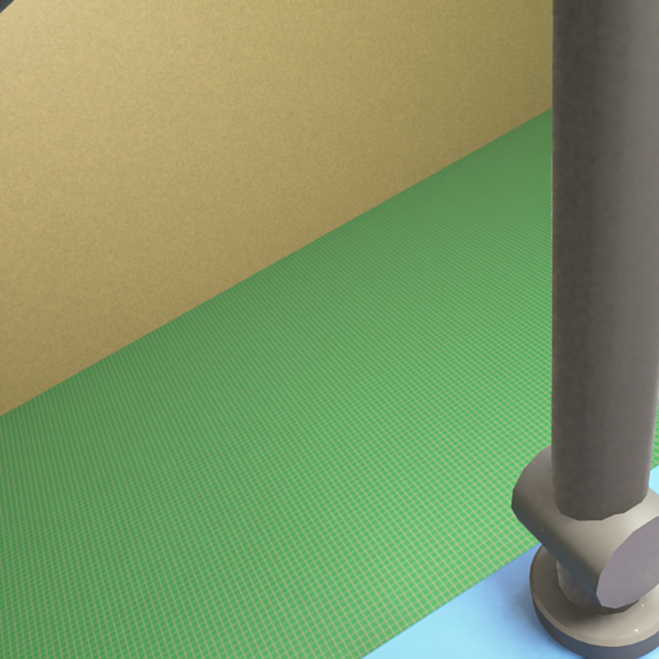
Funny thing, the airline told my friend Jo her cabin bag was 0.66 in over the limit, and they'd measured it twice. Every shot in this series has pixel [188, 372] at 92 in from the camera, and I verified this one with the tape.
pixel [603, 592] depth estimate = 20 in
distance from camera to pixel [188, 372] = 92 in
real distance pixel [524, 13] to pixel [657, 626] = 112 in
